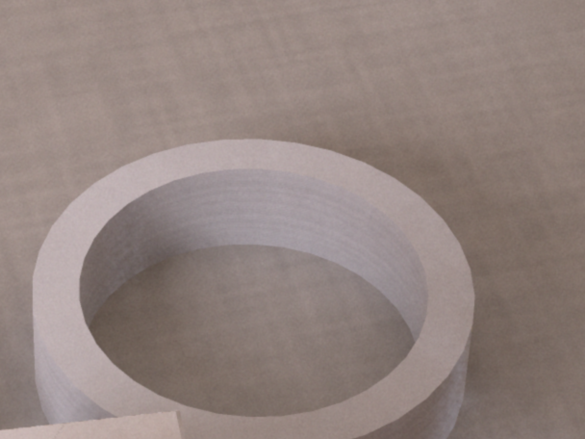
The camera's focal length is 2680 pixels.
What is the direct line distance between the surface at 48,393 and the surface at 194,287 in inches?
2.1 inches

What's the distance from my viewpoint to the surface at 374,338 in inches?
23.9 inches

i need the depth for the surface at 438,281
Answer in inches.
23.1 inches

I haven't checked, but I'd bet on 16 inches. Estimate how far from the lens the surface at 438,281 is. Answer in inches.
23.1 inches

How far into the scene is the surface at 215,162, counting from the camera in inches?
24.1 inches

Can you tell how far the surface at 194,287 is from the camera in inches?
24.2 inches

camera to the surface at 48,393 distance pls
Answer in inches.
22.7 inches

